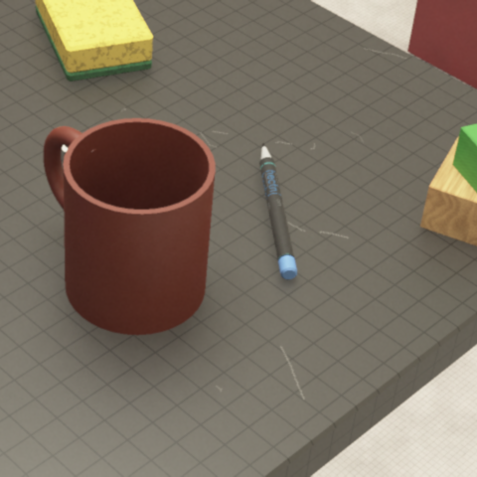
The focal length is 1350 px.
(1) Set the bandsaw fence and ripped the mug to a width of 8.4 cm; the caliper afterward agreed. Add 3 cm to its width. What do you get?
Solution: 11.4 cm
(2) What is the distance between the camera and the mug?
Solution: 74.4 cm
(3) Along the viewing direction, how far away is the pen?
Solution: 85.6 cm
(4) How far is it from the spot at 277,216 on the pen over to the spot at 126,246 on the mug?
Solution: 14.9 cm
